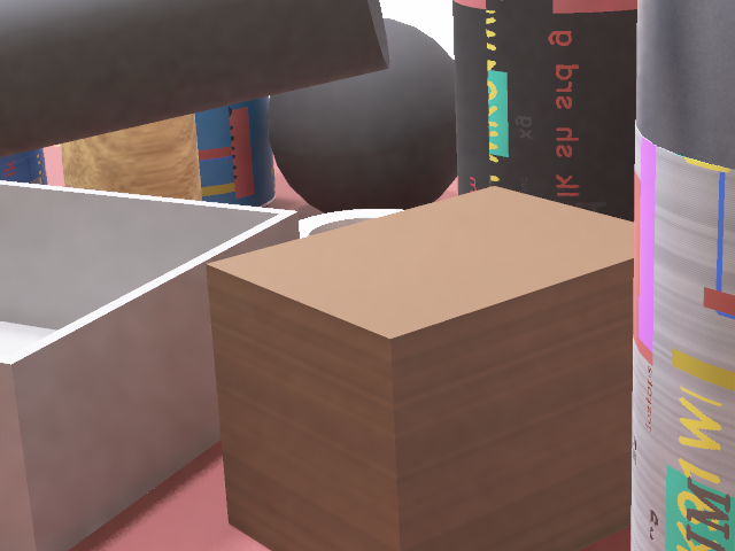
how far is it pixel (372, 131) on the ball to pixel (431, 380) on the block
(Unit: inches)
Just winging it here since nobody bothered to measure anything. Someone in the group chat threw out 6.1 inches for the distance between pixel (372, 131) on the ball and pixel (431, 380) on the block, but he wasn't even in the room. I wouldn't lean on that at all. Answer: 8.4
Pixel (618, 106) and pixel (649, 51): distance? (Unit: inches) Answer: 8
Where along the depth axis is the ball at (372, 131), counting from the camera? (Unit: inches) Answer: 17.6
